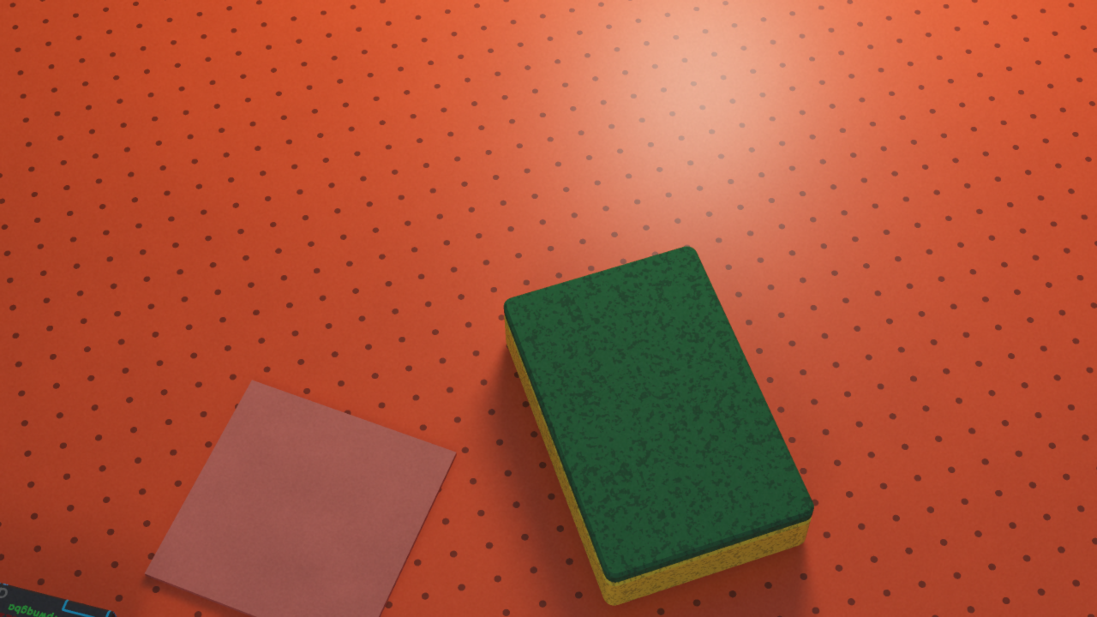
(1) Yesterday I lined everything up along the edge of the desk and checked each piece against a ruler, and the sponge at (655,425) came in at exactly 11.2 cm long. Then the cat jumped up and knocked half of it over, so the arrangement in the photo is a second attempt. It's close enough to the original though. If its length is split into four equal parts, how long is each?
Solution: 2.8 cm
